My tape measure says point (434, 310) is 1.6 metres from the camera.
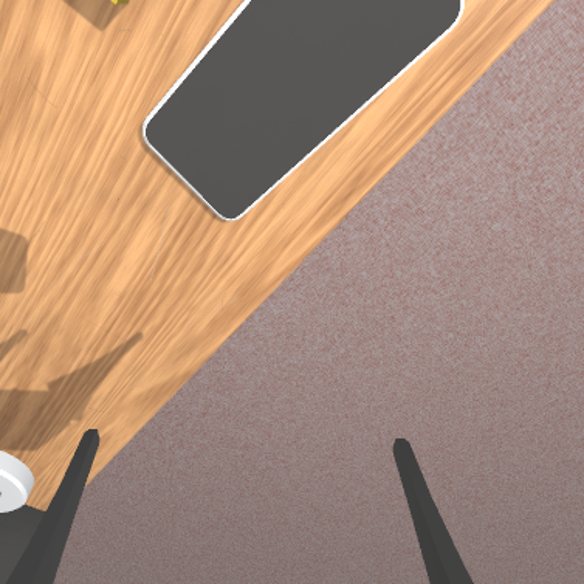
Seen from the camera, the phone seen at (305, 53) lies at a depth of 0.26 metres.
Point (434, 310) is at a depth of 1.6 metres.
